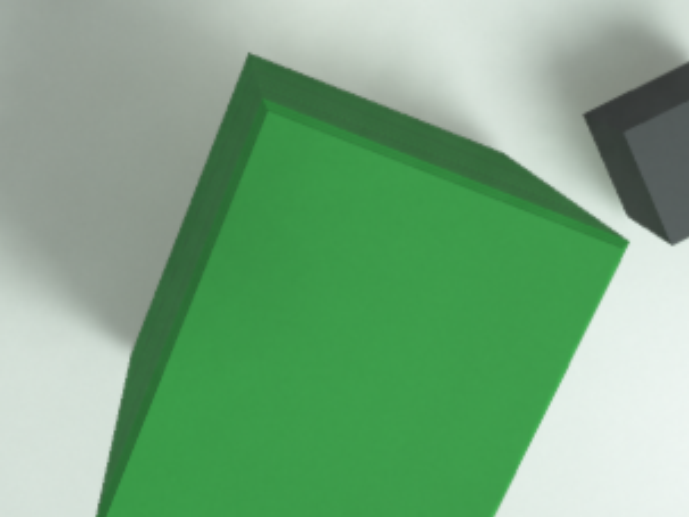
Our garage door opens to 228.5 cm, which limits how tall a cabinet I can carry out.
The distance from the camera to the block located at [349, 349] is 16.5 cm.
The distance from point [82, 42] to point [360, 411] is 10.2 cm.
